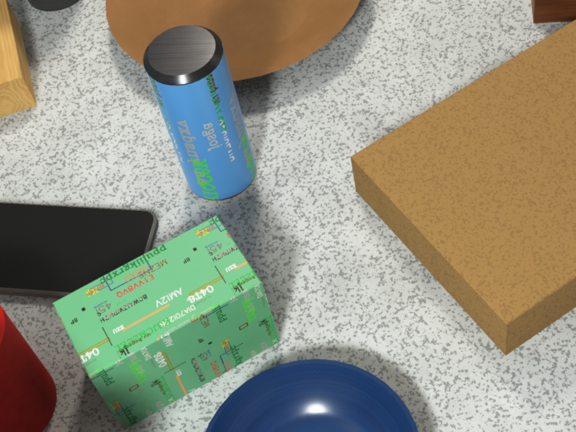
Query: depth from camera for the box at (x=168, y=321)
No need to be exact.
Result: 0.64 m
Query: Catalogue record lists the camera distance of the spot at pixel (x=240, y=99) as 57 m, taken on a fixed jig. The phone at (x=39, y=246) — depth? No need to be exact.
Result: 0.78 m
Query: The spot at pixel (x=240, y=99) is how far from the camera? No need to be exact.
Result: 57 m can't be right. It looks like about 0.84 m.
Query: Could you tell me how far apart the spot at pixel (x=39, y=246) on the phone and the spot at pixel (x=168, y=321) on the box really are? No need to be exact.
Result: 0.18 m
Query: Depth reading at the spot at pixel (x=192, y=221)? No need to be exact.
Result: 0.78 m
